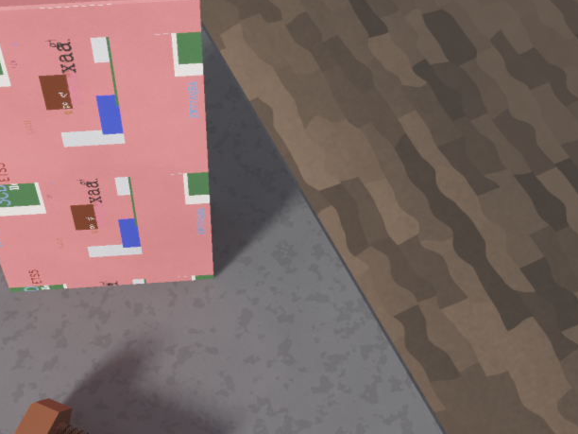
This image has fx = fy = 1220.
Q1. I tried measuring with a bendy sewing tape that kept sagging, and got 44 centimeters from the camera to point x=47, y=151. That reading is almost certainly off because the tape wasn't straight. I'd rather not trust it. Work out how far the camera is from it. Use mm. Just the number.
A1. 419

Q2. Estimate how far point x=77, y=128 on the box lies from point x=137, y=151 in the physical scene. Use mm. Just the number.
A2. 25

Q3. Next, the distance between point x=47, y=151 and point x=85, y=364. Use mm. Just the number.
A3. 109

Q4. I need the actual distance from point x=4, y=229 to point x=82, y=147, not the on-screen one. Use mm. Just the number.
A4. 63

